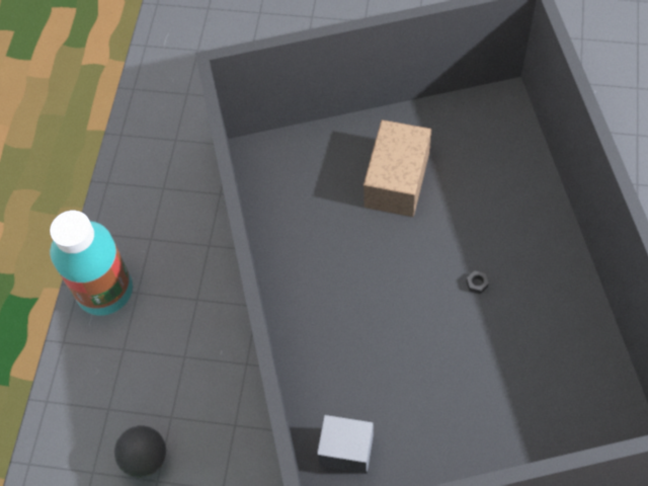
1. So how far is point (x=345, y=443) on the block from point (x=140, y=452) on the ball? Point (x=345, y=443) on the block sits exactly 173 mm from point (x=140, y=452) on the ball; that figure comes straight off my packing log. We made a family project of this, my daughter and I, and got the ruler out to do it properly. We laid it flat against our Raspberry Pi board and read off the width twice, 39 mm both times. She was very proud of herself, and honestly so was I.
173 mm
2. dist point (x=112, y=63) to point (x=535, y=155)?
1455 mm
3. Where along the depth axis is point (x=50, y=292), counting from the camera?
2023 mm
